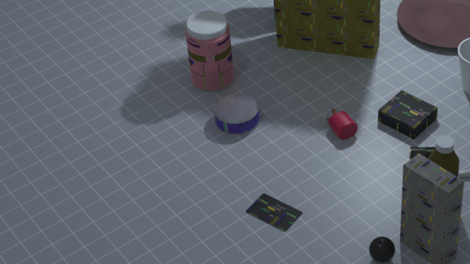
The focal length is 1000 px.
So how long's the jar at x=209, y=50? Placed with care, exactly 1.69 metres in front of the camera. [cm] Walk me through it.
Depth = 169.0 cm (as stated)
Opposite edges: (205, 11), (214, 90)
Apparent span = √((214 - 205)² + (90 - 11)²) = 80 px
Physical span = depth × apparent span / focal length = 169.0 × 80 / 1000 = 13.5 cm
